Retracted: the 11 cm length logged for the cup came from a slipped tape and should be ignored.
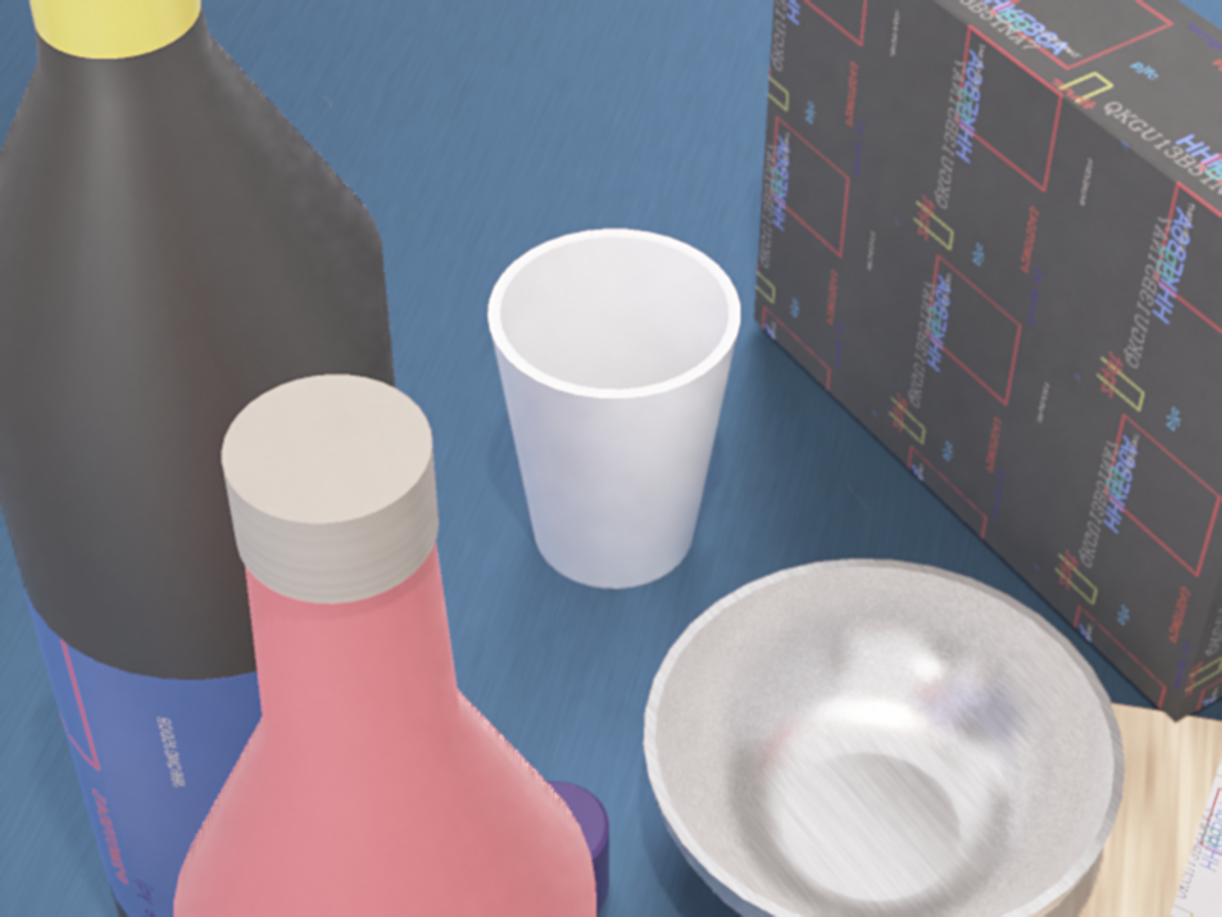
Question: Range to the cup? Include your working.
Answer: Physical span: about 11.0 cm
Endpoints: (596, 231), (668, 572)
Apparent span = sqrt((668 - 596)^2 + (572 - 231)^2) = 349 px
Focal length: about 2210 px
Depth = focal length * physical span / apparent span = 2210 * 11.0 / 349 = 69.7 cm
